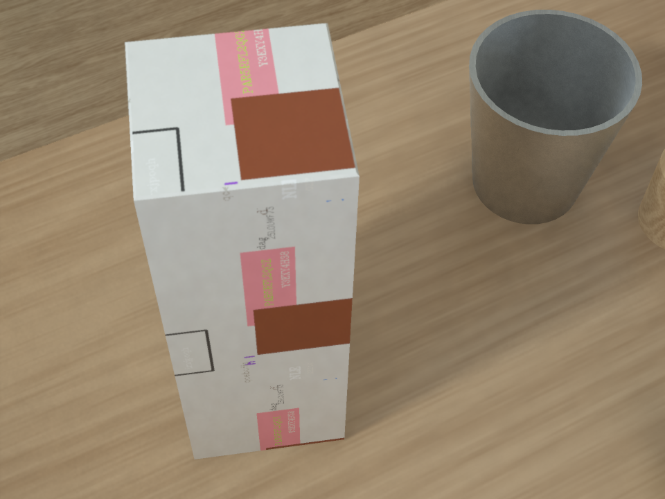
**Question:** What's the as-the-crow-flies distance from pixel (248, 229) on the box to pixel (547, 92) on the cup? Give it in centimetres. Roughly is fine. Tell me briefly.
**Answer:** ~26 cm

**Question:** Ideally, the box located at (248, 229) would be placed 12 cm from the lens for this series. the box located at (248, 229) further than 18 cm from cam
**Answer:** yes

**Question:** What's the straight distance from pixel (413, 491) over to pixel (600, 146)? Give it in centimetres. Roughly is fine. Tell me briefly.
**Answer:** roughly 18 cm

